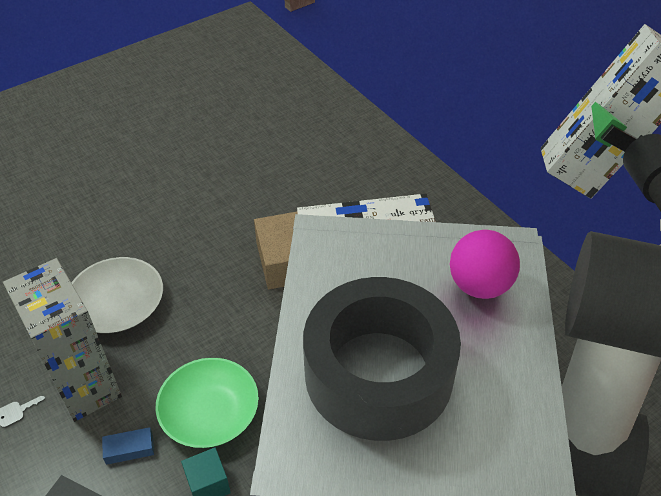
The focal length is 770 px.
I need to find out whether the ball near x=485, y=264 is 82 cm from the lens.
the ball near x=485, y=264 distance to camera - 60 cm
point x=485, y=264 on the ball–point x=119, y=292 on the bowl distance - 60 cm
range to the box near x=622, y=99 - 93 cm
